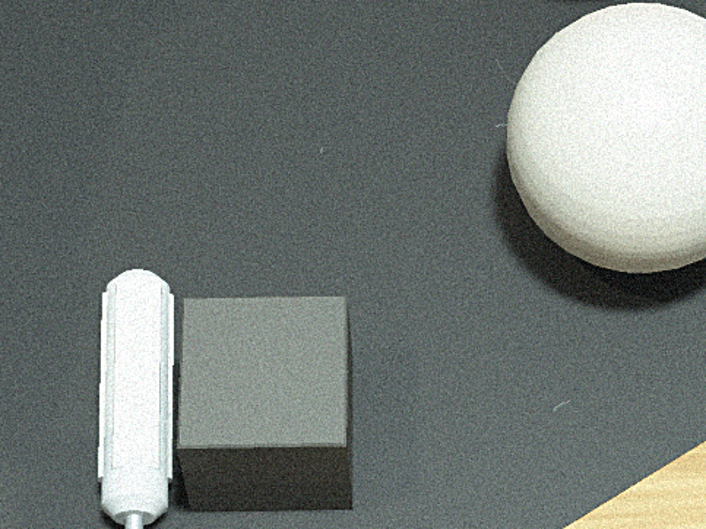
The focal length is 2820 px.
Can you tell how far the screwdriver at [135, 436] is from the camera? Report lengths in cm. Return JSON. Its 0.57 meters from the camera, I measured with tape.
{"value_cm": 57}
